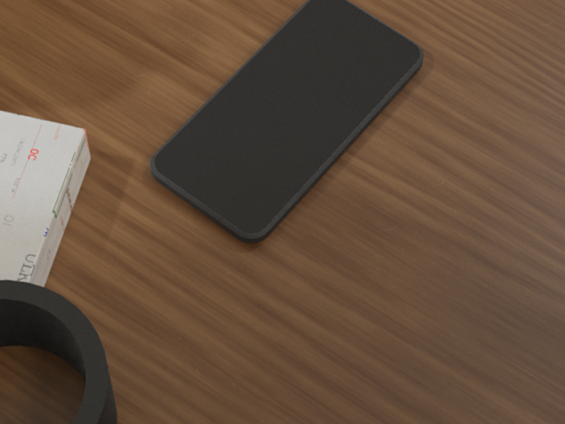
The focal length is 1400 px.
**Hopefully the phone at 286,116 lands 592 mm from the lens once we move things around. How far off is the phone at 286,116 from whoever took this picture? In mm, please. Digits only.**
689

